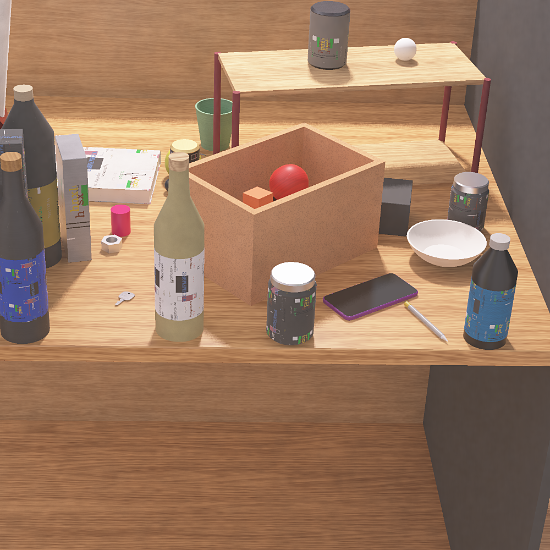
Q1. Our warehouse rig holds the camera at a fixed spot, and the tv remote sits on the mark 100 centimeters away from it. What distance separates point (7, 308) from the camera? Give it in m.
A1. roughly 1.84 m

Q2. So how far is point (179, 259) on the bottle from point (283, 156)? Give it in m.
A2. roughly 0.44 m

